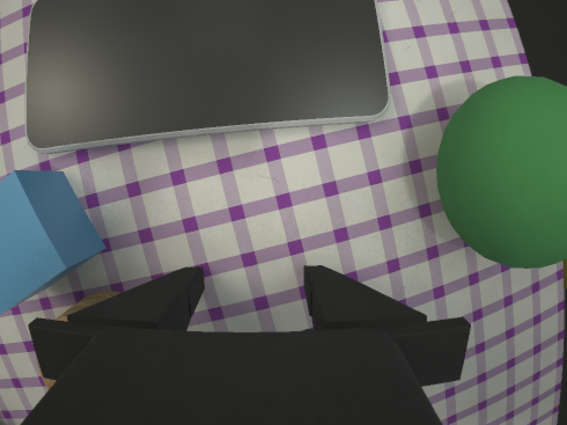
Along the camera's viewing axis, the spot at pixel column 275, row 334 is 8.5 centimeters out.
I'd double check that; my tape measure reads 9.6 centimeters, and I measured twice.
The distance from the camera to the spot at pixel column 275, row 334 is 9.6 centimeters.
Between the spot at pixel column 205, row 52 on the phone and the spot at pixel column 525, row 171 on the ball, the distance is 14 centimeters.
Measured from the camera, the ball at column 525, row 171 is 11 centimeters away.
